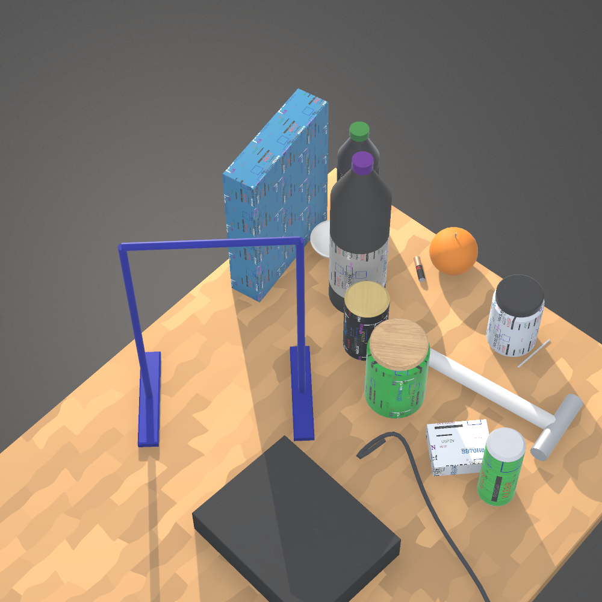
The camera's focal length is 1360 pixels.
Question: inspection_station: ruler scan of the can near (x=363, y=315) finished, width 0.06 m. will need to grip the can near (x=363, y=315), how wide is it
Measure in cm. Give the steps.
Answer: Real size ~ 6.0 cm (your figure)
No estimate is needed, so the answer is 6.0 cm.
